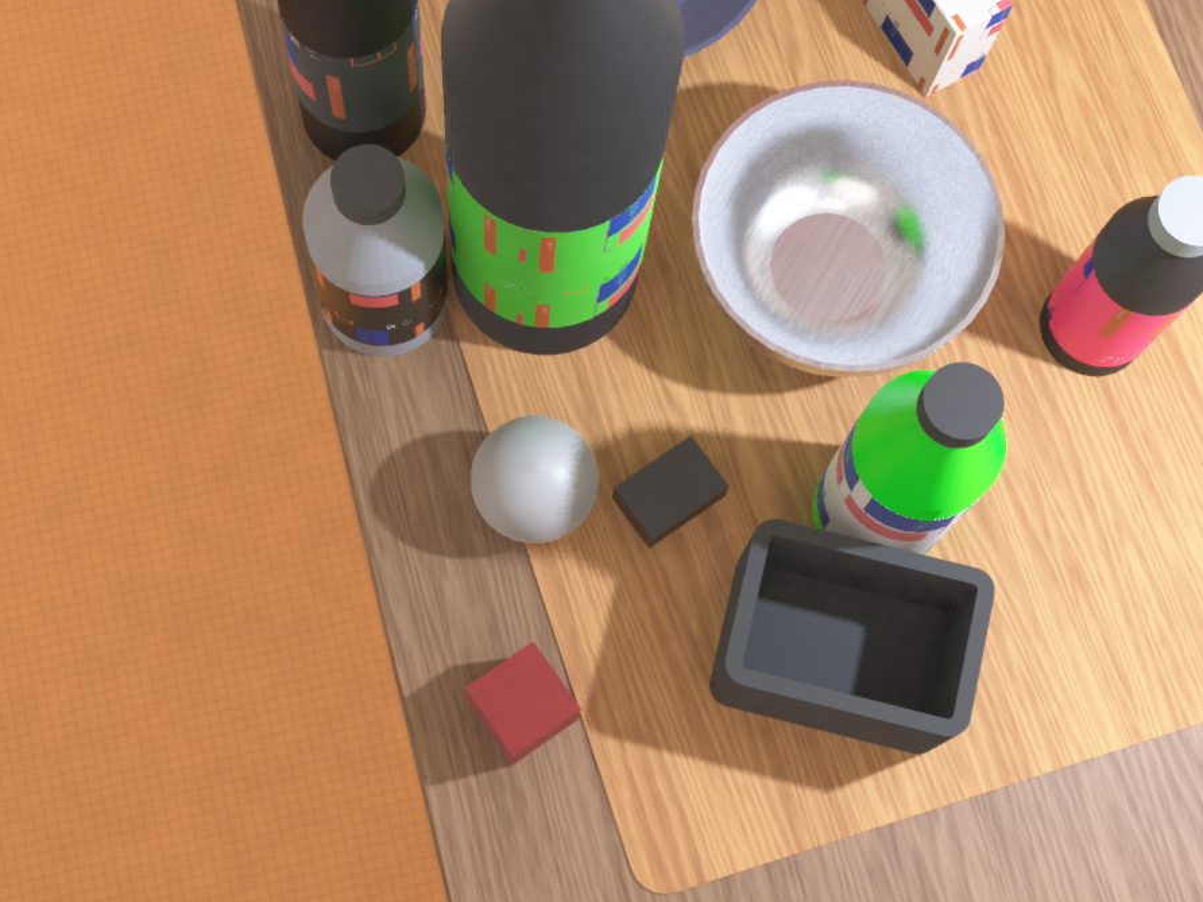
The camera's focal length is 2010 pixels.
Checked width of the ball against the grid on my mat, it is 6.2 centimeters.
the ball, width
6.2 centimeters

